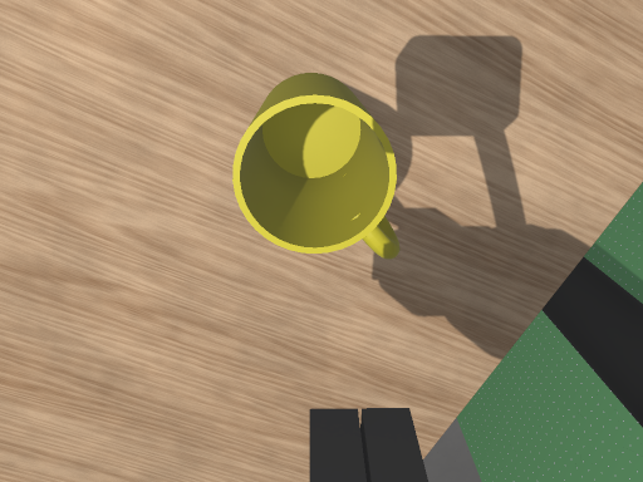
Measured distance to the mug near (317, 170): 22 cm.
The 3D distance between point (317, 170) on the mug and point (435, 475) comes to 124.6 cm.
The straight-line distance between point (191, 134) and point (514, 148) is 15.9 cm.
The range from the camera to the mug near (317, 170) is 22 cm.
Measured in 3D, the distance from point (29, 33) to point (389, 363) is 25.2 cm.
